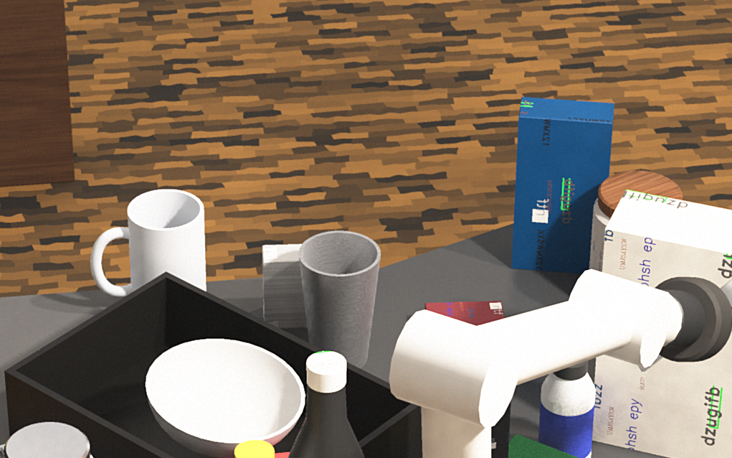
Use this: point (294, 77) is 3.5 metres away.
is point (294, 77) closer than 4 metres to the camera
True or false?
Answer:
True
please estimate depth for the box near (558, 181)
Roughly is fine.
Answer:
The range from the camera to the box near (558, 181) is 2 metres.
